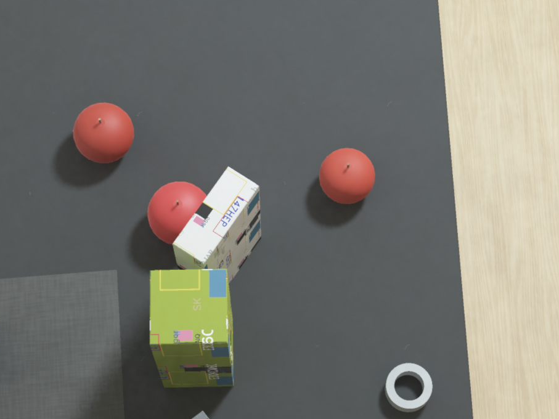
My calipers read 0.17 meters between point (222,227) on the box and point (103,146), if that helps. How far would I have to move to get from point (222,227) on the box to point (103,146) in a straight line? 0.17 meters
